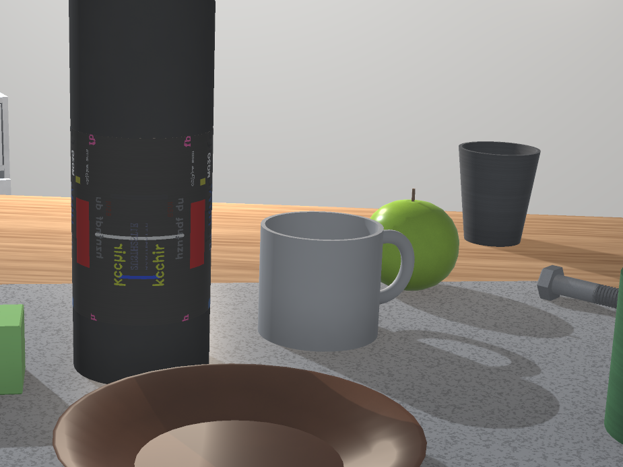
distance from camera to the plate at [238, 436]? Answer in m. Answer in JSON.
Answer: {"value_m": 0.624}
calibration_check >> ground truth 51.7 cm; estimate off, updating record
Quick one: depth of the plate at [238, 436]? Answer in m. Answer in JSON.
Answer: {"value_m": 0.517}
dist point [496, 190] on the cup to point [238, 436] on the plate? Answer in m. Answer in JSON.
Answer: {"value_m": 0.412}
